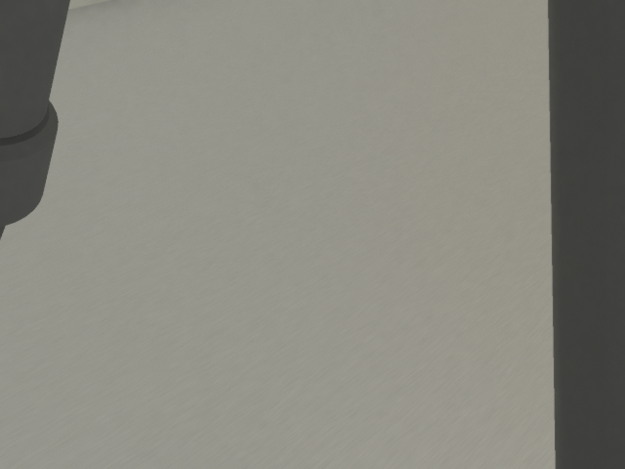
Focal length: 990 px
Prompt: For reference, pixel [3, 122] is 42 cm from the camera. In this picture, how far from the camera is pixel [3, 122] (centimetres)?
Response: 42 cm

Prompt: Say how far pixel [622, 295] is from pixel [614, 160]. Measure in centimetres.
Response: 2.6 cm

